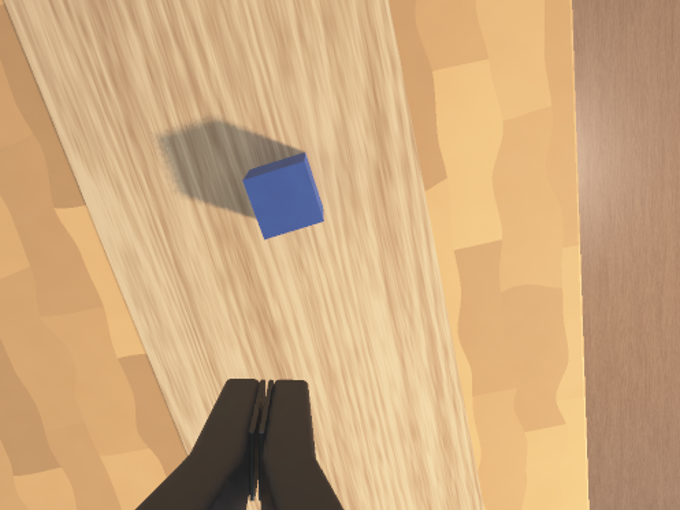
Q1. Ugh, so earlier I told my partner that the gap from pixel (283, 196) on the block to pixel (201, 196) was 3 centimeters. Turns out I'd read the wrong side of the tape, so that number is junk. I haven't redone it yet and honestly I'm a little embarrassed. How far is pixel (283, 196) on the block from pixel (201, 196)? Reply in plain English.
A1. I get 6.4 centimeters.

